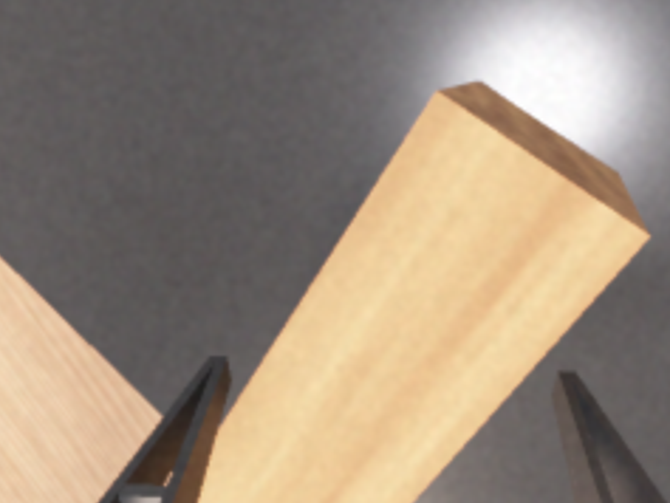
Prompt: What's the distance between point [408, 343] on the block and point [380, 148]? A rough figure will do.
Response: Approx. 6 cm.

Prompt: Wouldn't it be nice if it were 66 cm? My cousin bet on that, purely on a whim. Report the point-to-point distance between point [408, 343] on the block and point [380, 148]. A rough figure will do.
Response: Approx. 6 cm.

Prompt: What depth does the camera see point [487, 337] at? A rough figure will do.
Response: Approx. 9 cm.

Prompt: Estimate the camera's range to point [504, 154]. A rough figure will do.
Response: Approx. 8 cm.

